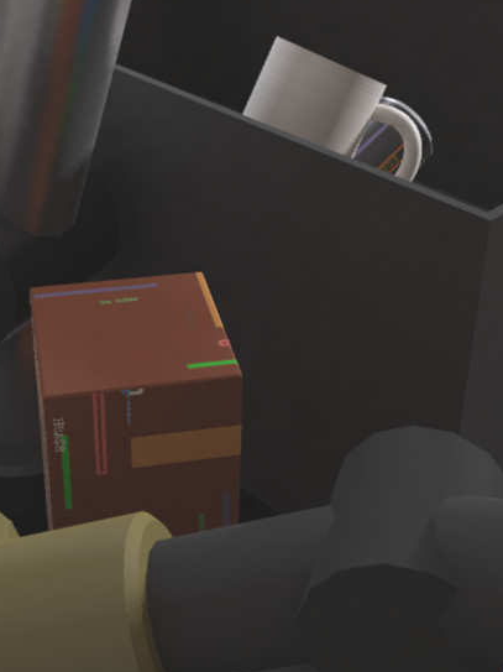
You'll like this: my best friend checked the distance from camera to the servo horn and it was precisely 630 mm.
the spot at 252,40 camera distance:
1066 mm
